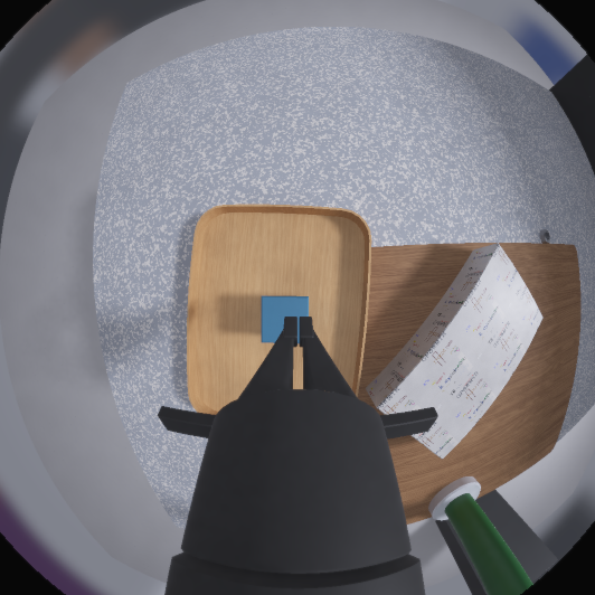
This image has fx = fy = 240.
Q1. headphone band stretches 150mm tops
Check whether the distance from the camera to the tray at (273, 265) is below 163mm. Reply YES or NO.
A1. NO

